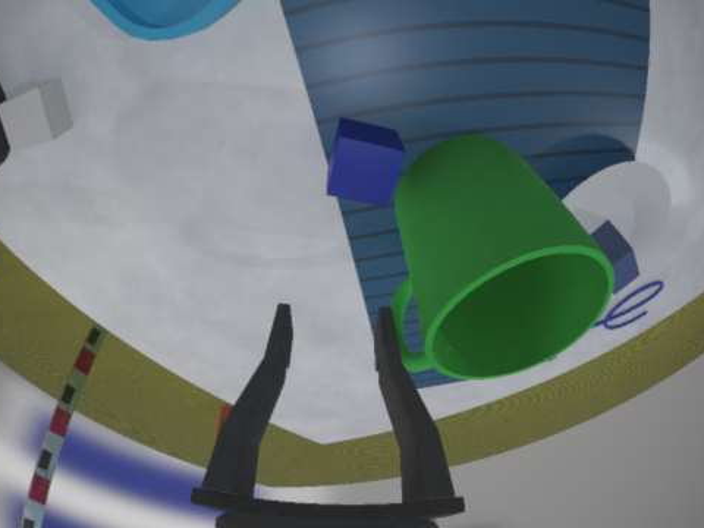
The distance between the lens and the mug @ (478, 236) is 10.6 cm.
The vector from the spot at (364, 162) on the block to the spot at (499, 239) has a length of 6.7 cm.
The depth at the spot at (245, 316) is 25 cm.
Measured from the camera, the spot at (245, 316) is 25 cm away.
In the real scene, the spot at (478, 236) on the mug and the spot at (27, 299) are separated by 227.2 cm, point to point.
